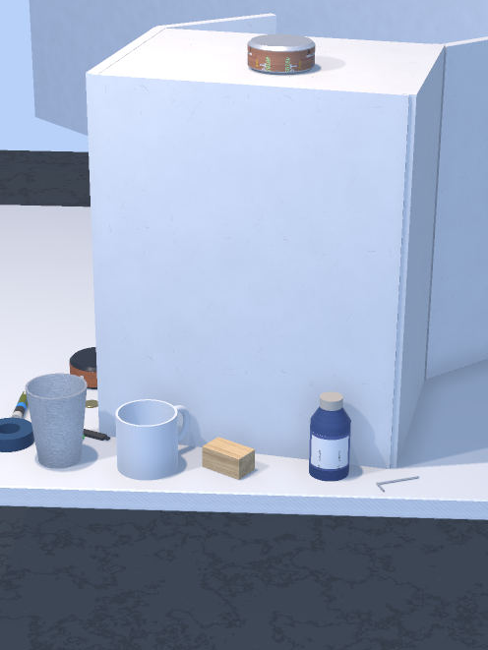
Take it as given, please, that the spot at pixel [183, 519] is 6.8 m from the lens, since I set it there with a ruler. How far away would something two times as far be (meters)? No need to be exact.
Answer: 13.6 m
